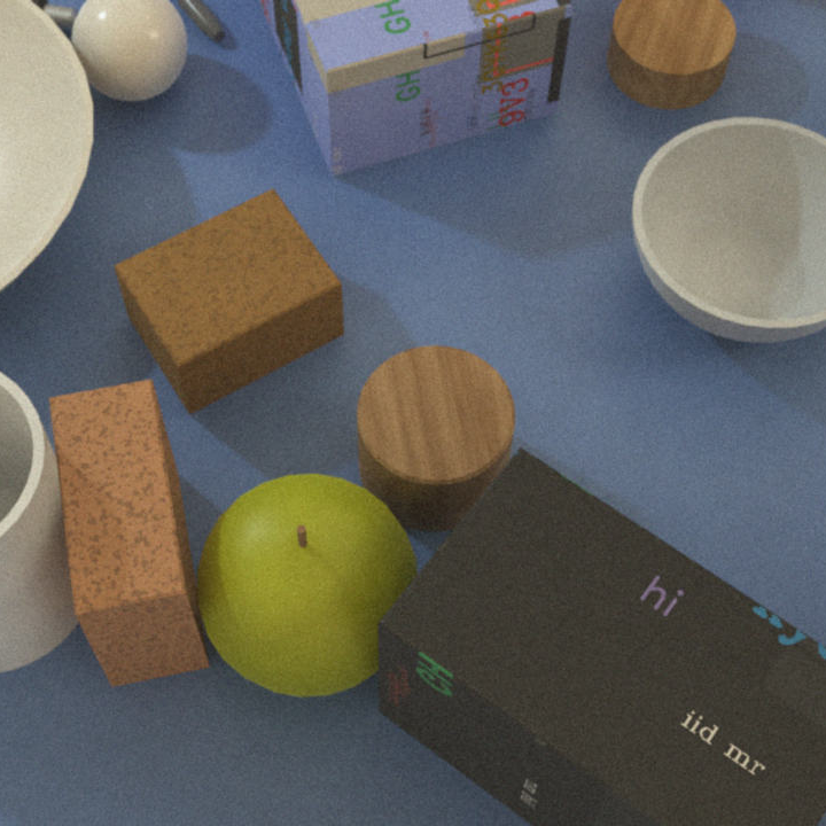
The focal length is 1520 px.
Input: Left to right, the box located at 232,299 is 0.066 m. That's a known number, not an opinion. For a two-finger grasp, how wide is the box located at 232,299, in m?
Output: 0.066 m
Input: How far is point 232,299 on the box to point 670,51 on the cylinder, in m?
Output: 0.197 m
